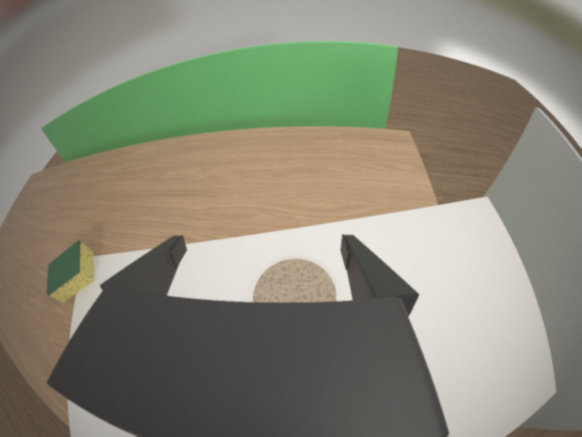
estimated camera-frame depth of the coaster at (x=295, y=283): 9.8 inches
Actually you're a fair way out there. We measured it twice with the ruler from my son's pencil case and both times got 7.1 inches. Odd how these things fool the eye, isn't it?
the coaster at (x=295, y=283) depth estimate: 7.1 inches
